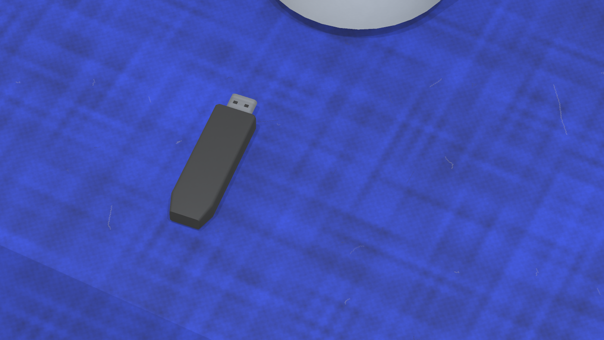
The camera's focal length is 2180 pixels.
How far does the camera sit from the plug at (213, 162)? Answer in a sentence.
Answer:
The plug at (213, 162) sits about 0.655 meters away.
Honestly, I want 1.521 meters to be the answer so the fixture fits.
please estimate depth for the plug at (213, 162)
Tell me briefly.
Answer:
Looks like 0.655 meters.
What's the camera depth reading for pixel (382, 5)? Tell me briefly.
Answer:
Depth: 0.678 meters.
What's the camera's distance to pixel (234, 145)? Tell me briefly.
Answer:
0.659 meters, roughly.
